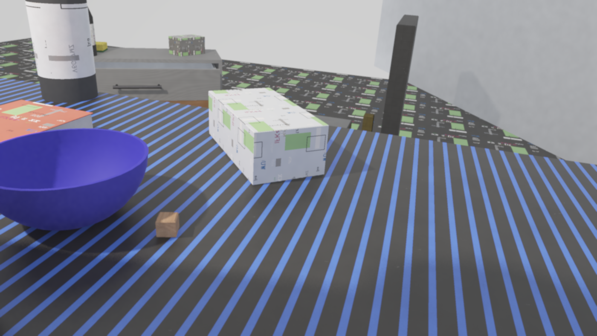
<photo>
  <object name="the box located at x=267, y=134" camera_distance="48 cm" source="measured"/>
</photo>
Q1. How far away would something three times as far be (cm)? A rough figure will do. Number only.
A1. 144

